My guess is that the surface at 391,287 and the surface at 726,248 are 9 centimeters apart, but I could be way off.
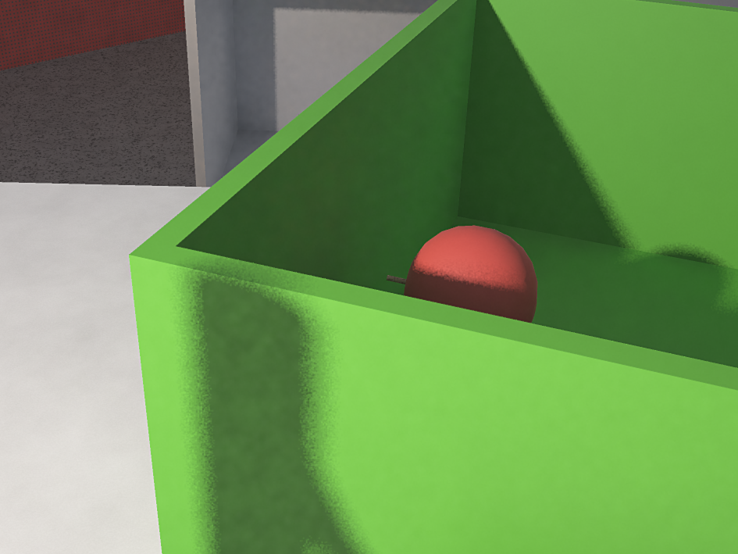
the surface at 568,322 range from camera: 57.6 centimeters
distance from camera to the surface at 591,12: 59.3 centimeters
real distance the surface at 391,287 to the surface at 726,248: 23.8 centimeters
